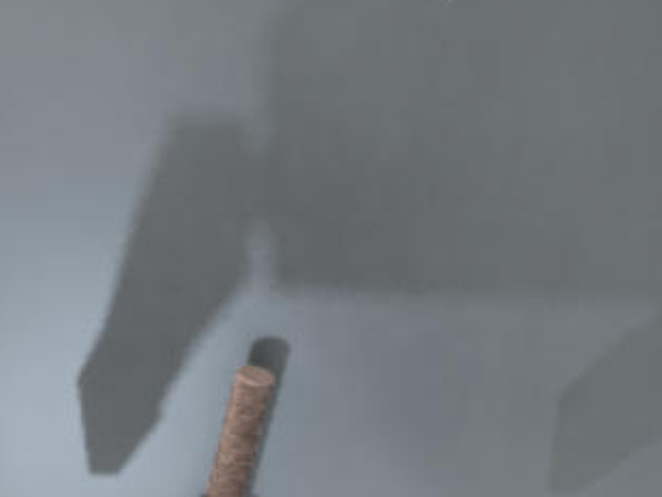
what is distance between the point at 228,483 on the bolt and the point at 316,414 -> 0.9 in.
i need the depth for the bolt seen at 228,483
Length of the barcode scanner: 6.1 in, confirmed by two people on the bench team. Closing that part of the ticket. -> 5.4 in.
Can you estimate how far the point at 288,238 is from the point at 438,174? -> 1.2 in.
